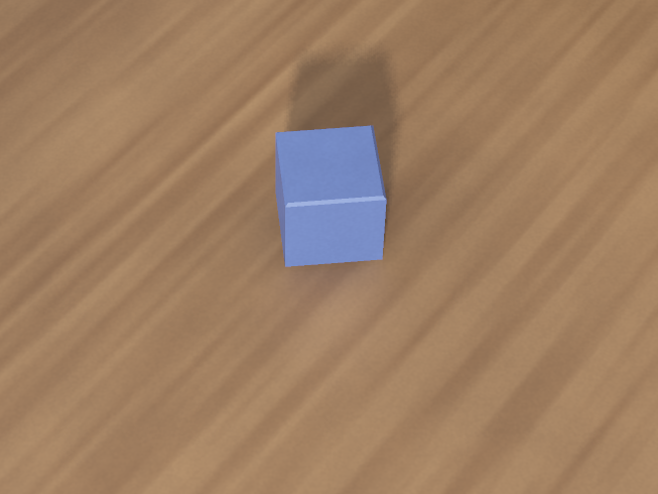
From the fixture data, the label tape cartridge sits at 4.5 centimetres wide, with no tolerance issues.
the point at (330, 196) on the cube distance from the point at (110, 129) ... 5.9 centimetres
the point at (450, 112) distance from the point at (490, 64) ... 1.7 centimetres
